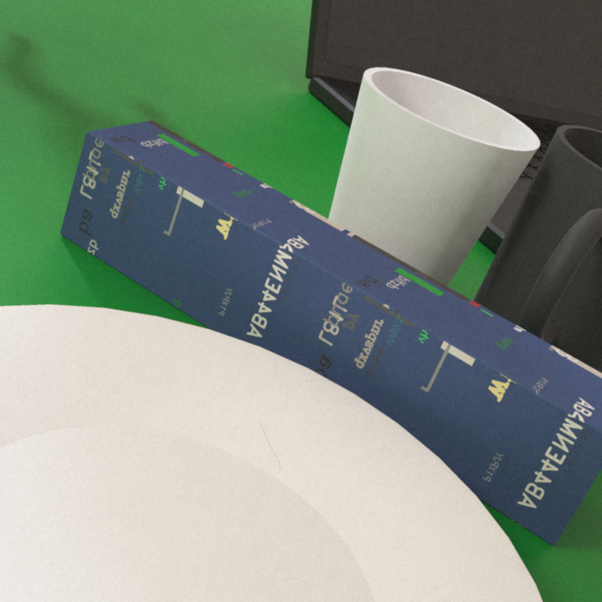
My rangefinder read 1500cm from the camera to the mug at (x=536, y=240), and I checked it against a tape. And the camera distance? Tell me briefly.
It looks closer to 38.8cm, so I'd double-check that 1500cm.
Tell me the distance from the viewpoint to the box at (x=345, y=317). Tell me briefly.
The depth is 31.9cm.
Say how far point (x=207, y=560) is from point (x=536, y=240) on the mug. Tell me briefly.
I get 20.3cm.
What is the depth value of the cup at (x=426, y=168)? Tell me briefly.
The camera is 36.1cm from the cup at (x=426, y=168).
